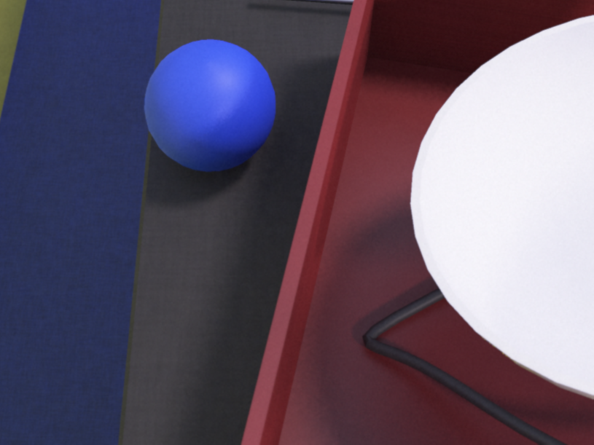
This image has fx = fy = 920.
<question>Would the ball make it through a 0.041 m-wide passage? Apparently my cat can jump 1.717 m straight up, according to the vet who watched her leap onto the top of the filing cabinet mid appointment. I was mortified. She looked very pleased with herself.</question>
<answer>Nope.</answer>
